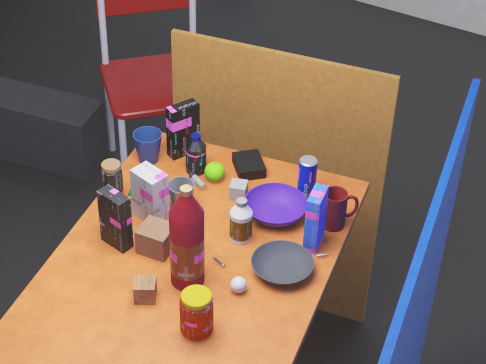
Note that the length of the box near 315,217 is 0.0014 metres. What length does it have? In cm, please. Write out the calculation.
0.0014 metres can't be right, so I'll go by the picture.
Distance from the camera ≈ 251.2 cm
Edge pixels: (311, 253), (318, 183)
Apparent span = √((318 − 311)² + (253 − 183)²) = 70 px
Focal length ≈ 930 px
Real span = distance from the camera × apparent span ÷ focal length = 251.2 × 70 ÷ 930 = 18.9 cm
